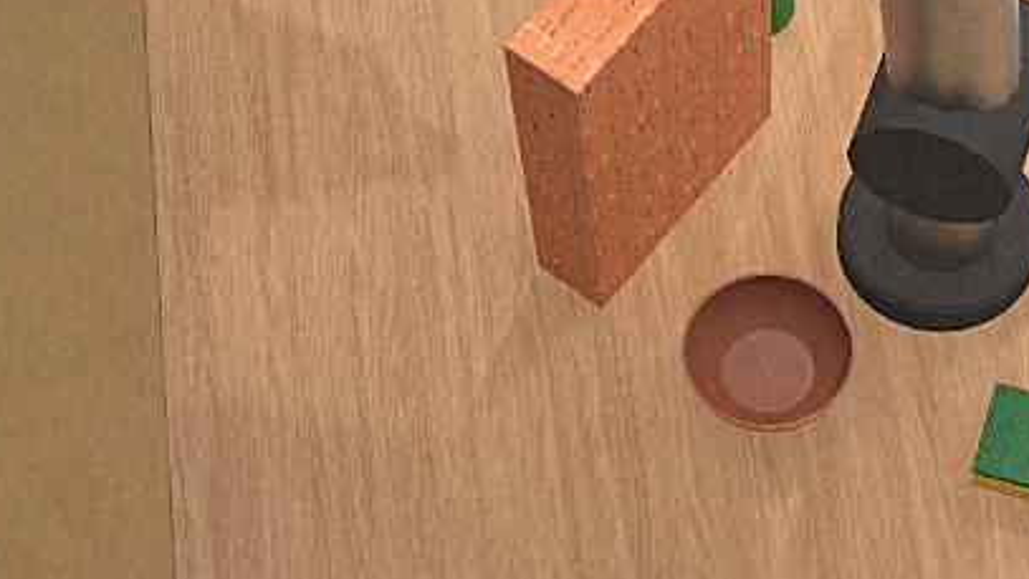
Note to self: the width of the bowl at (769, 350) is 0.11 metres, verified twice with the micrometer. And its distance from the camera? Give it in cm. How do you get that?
Physical size ≈ 11.0 cm (your figure)
Edges: (709, 408), (827, 290)
Size in pixels = √((827 − 709)² + (408 − 290)²) = 167 px
Focal length ≈ 2690 px
Depth = focal length × physical size ÷ size in pixels = 2690 × 11.0 ÷ 167 = 177.2 cm
